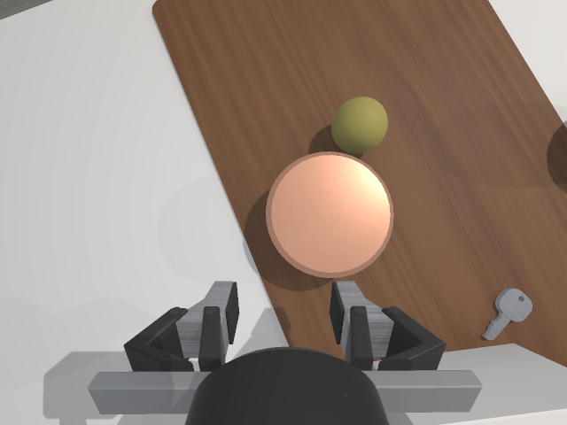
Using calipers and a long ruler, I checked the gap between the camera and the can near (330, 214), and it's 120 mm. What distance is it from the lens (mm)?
120 mm.

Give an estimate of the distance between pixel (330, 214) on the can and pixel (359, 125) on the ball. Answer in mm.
About 48 mm.

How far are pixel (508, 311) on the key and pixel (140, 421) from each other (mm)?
About 219 mm.

